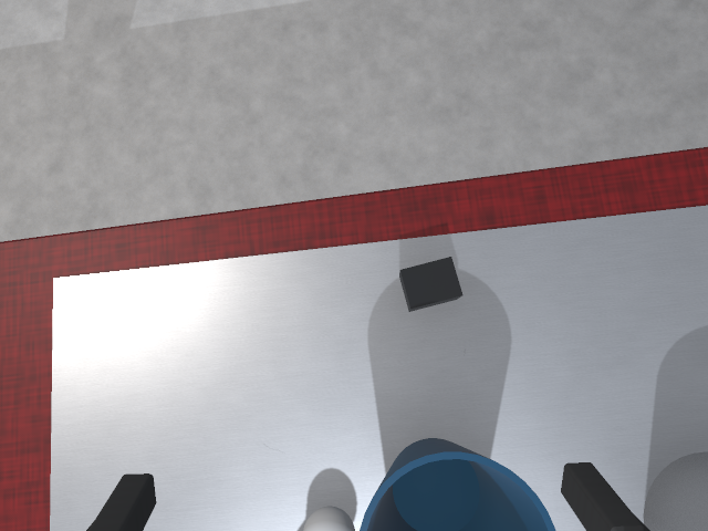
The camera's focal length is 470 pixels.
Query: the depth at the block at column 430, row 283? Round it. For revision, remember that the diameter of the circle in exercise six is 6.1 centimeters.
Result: 29 centimeters
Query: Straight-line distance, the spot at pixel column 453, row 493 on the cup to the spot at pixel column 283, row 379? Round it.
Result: 13 centimeters
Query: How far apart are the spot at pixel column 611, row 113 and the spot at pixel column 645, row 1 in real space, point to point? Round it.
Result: 32 centimeters
